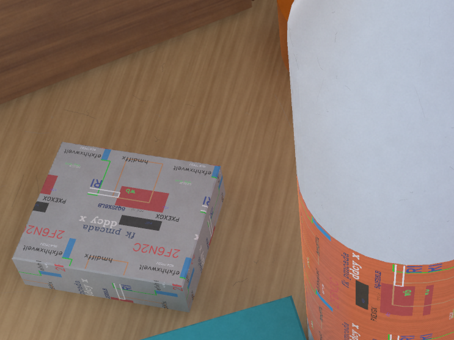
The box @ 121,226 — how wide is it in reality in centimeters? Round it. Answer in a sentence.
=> The box @ 121,226 has a width of 9 centimeters.
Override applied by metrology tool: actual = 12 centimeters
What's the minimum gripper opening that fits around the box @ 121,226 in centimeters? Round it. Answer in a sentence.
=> Width-wise, the box @ 121,226 comes in at 12 centimeters.
